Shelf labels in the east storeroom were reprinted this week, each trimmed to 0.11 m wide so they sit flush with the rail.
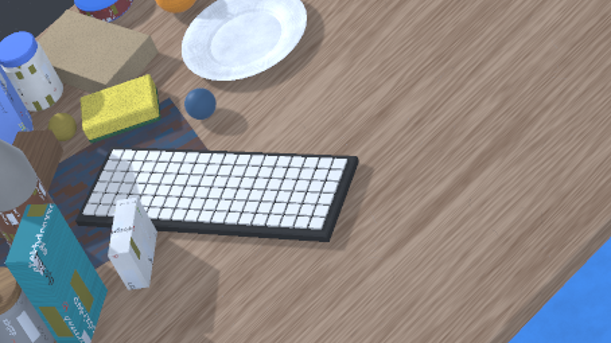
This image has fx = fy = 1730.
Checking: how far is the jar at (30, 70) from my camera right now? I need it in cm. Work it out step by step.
Actual size ≈ 6.0 cm
Endpoints: (10, 82), (48, 60)
Apparent size = √((48 − 10)² + (82 − 60)²) = 44 px
Distance = focal length × actual size / apparent size = 1730 × 6.0 / 44 = 235.9 cm
